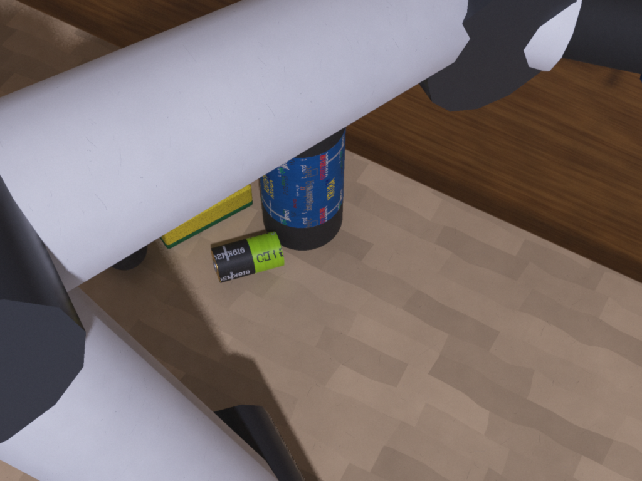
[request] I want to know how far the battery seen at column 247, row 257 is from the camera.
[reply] ~1083 mm
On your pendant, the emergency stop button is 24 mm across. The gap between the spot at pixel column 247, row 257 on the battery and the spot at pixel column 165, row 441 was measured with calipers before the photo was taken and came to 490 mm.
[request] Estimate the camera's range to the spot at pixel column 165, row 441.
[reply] ~601 mm
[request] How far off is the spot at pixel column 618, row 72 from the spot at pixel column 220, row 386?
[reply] ~599 mm
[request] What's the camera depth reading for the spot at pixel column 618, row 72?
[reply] ~1338 mm
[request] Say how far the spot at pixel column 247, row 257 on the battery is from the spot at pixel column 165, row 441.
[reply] 490 mm
